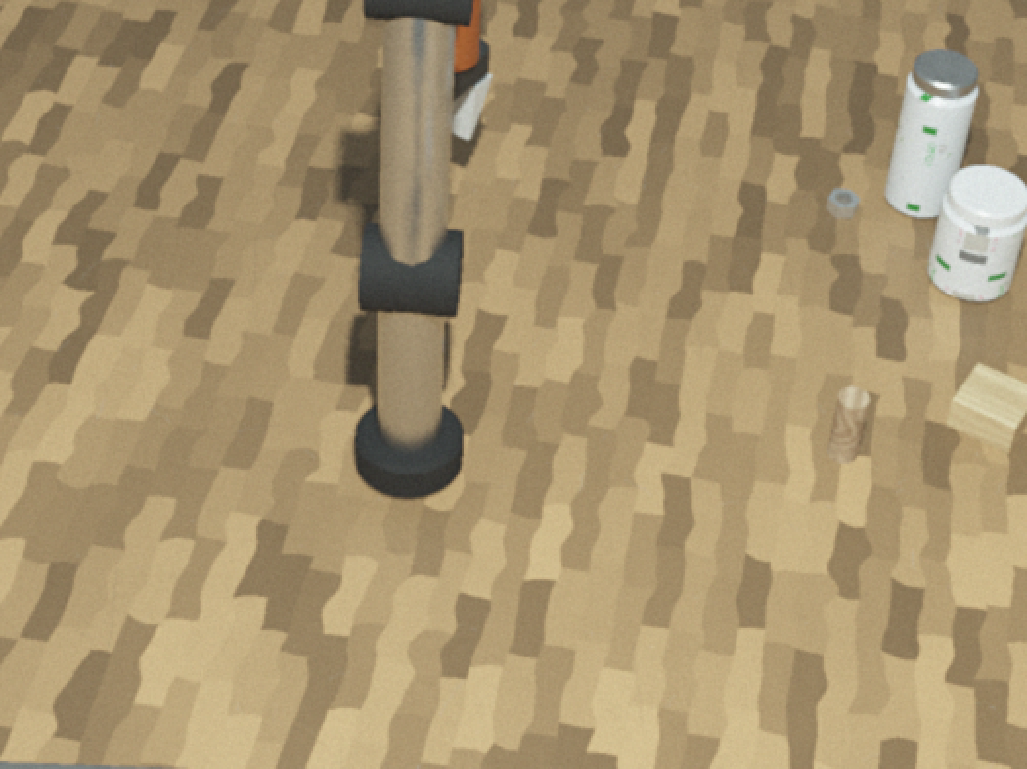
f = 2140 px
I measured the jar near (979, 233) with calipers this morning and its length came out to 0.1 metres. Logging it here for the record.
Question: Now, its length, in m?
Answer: 0.1

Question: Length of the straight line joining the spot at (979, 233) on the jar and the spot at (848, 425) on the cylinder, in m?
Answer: 0.2

